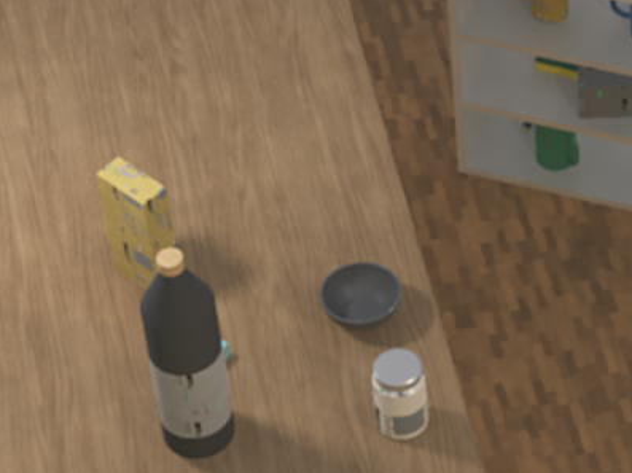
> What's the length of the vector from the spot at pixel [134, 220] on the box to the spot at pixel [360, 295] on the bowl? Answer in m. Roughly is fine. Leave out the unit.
0.3
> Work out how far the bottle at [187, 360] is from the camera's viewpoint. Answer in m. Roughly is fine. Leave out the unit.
3.3
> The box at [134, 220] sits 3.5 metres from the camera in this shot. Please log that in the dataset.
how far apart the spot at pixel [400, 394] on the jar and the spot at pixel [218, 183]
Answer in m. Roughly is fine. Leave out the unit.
0.5
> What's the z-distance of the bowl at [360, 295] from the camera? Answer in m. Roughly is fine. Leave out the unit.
3.6
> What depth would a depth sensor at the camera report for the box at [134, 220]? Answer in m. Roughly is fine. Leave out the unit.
3.5
